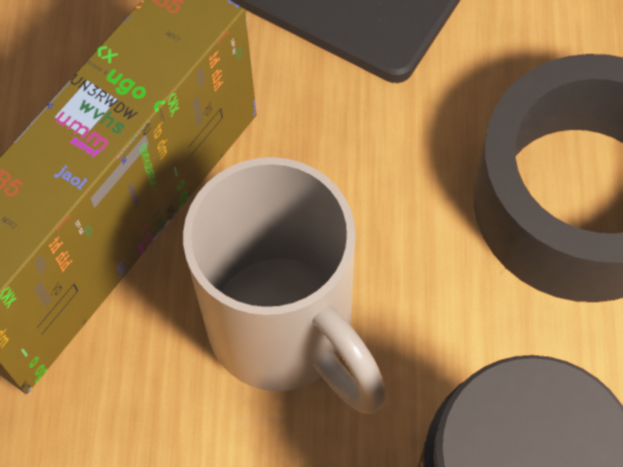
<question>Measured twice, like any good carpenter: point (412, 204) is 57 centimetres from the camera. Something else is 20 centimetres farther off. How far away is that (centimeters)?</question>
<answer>77 centimetres</answer>
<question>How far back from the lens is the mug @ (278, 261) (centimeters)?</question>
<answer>approx. 55.5 centimetres</answer>
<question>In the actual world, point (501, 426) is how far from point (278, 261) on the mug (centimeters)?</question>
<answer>approx. 17.6 centimetres</answer>
